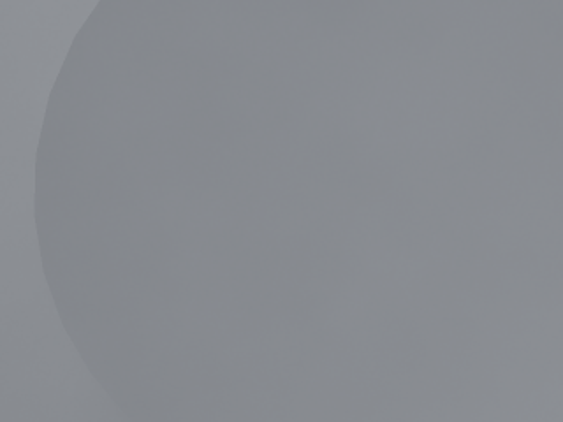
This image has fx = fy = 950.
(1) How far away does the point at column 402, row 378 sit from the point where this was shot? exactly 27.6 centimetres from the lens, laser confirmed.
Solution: 27.6 centimetres.
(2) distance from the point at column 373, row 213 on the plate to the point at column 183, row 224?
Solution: Approx. 5.2 centimetres.
